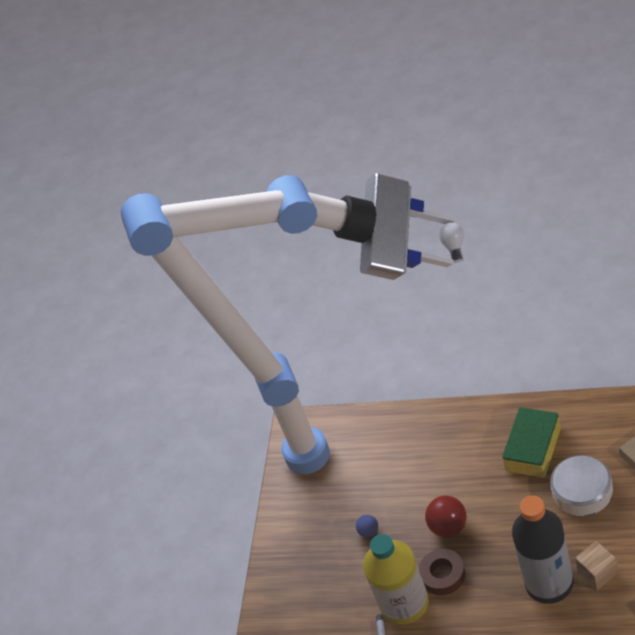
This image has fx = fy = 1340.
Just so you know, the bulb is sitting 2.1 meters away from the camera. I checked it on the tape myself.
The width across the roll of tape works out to 0.07 meters.
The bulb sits 2.1 meters from the camera.
